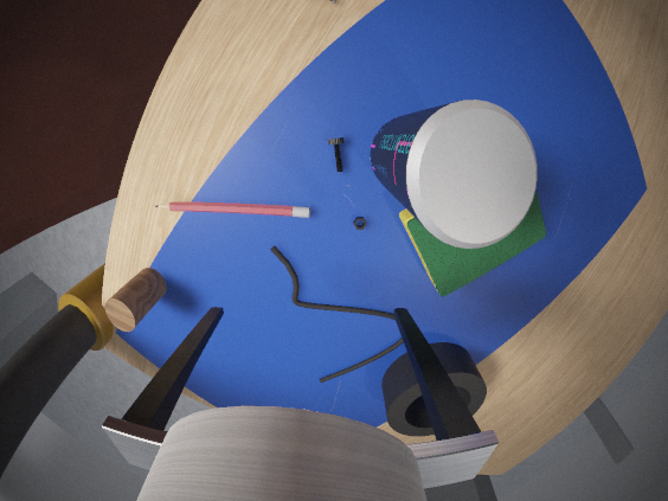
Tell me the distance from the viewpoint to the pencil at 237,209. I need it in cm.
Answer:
Looks like 22.7 centimetres.
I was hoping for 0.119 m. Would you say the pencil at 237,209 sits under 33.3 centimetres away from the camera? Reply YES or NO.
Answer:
YES
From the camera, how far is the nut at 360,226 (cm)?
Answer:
Approximately 23.9 centimetres.
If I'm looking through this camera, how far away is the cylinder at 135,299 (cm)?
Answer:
Roughly 21.3 centimetres from the viewpoint.
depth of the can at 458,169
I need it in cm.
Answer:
It's 10.6 centimetres away.
